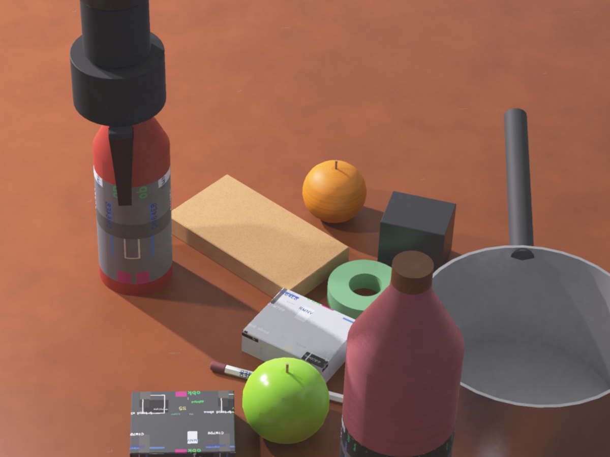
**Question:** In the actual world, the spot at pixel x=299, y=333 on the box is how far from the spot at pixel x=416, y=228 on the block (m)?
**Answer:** 0.16 metres

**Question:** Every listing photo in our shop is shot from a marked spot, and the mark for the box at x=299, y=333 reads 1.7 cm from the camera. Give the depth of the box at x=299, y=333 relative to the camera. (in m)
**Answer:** About 1.68 metres, going by the photo. Is 1.7 cm a typo?

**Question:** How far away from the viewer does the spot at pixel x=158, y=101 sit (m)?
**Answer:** 1.48 metres

